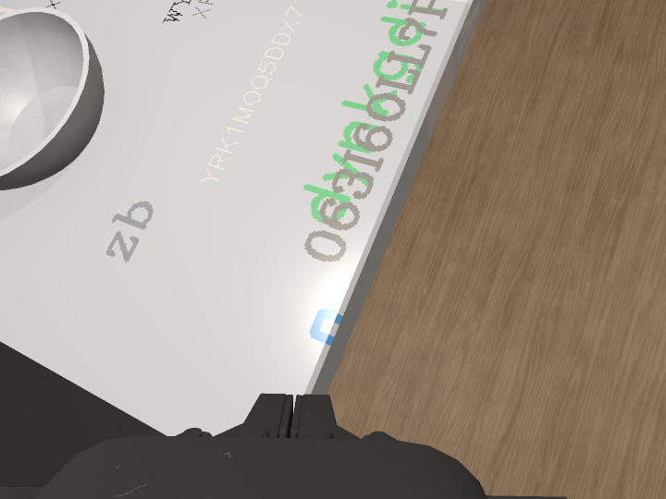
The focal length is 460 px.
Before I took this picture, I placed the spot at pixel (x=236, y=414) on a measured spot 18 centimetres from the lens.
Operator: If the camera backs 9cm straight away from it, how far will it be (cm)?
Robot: It works out to 27cm.
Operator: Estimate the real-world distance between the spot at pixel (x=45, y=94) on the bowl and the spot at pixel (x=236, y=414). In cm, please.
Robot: 20.9cm
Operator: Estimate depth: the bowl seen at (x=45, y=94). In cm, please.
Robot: It's 25.7cm away.
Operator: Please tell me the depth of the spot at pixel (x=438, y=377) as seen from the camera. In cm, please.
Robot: 93.5cm from the camera.
